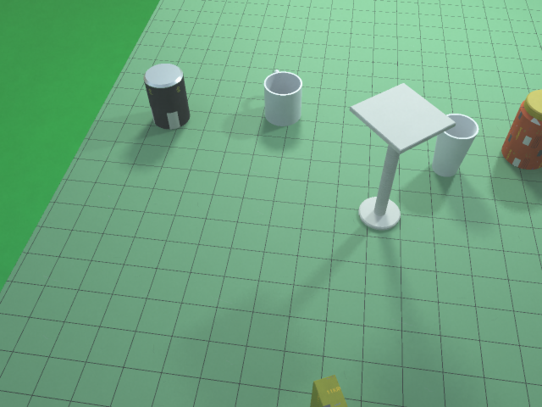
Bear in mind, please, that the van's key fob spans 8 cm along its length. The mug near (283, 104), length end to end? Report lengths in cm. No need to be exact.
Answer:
11 cm.
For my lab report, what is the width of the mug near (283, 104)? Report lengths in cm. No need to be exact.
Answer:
7 cm.
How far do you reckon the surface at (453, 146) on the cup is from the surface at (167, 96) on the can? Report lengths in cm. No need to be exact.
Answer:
52 cm.
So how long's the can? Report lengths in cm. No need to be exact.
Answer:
12 cm.
